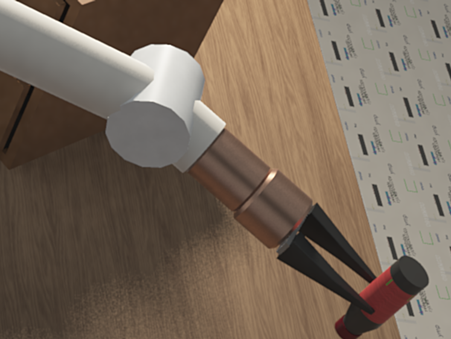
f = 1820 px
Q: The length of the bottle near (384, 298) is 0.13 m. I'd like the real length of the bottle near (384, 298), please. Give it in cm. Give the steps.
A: True span: about 13.0 cm (your figure)
Answer: 13.0 cm
